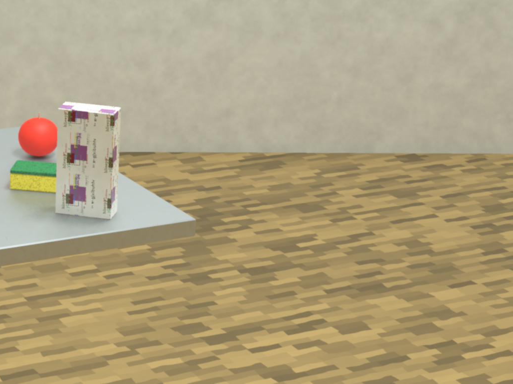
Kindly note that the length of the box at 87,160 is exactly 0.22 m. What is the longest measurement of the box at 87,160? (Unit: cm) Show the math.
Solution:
True span ~ 22.0 cm (given)
Answer: 22.0 cm
